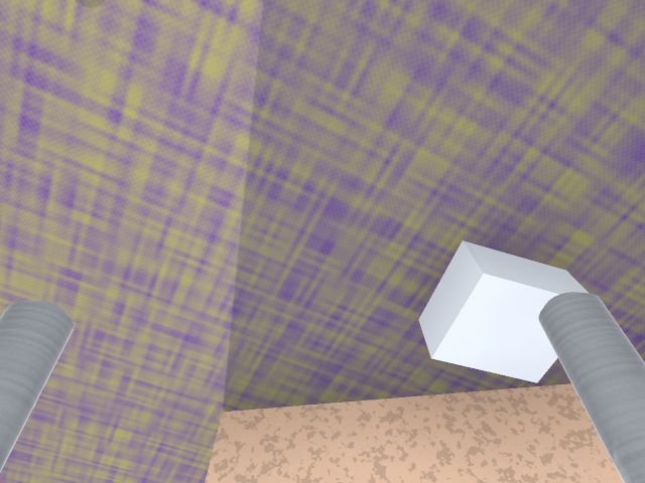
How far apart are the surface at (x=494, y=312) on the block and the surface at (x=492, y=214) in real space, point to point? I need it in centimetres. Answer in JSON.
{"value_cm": 3}

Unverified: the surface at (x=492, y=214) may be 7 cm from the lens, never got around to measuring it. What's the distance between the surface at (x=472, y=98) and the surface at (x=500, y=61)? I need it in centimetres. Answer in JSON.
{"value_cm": 1}

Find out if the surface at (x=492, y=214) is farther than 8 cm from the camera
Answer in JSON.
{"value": true}

